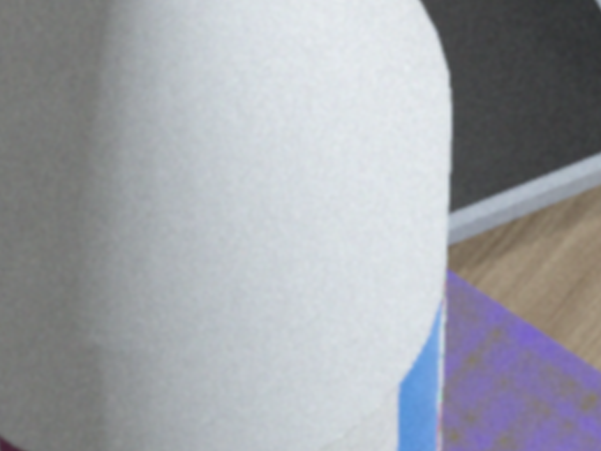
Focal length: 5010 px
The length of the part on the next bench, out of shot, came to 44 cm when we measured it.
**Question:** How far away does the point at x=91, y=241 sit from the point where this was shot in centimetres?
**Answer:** The depth is 64.1 cm.

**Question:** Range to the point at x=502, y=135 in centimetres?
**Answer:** It's roughly 87.9 cm from the lens.

